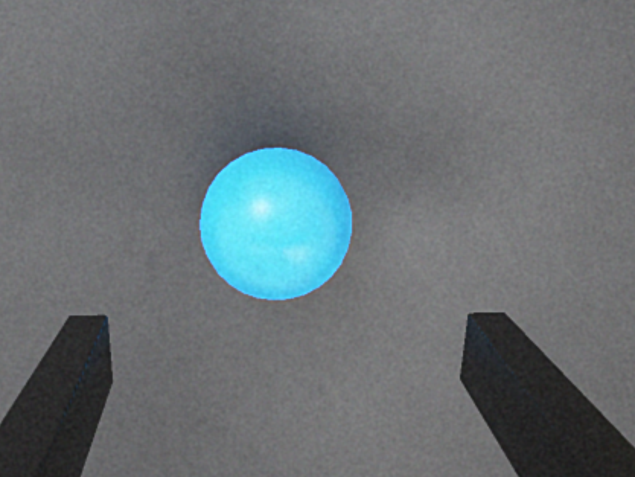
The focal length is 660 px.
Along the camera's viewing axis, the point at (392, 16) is 8.2in out.
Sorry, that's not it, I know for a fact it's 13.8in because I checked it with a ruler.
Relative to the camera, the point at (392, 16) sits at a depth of 13.8in.
